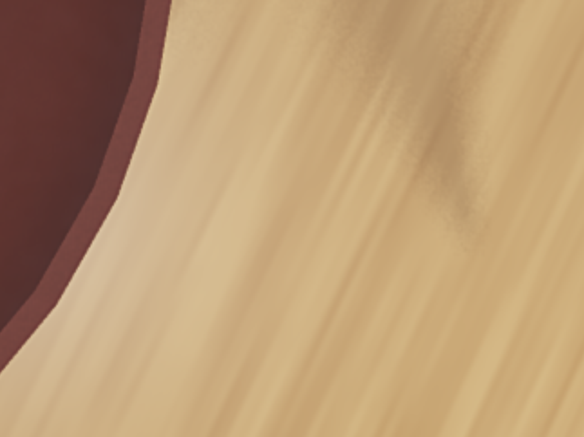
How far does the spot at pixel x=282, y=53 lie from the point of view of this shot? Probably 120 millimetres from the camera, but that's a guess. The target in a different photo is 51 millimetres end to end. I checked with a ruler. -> 164 millimetres
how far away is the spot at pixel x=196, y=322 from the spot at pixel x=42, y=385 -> 27 millimetres
